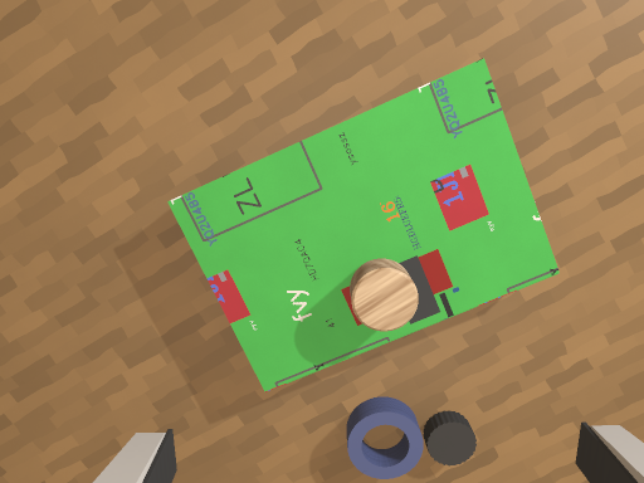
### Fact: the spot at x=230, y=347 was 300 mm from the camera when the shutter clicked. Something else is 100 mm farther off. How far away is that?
That would be 400 mm.

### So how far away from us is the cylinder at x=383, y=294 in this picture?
242 mm.

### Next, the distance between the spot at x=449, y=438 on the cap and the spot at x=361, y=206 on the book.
I get 158 mm.

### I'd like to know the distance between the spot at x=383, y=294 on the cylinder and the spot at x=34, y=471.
266 mm

